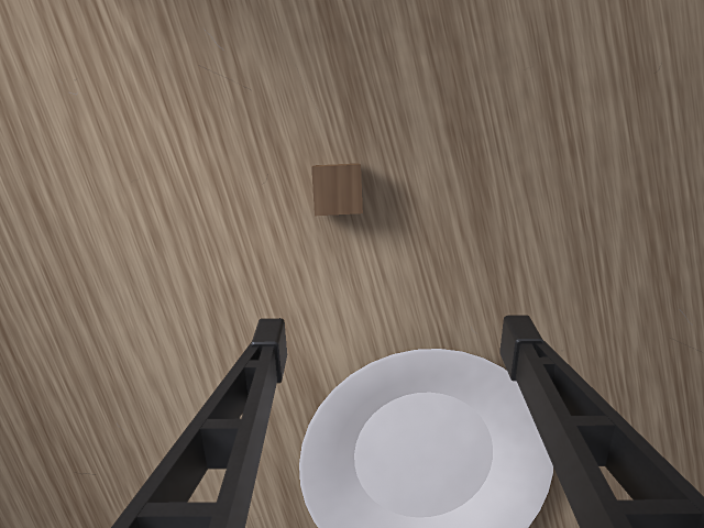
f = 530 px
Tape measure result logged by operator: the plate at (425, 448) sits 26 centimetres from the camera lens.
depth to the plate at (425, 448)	26 centimetres
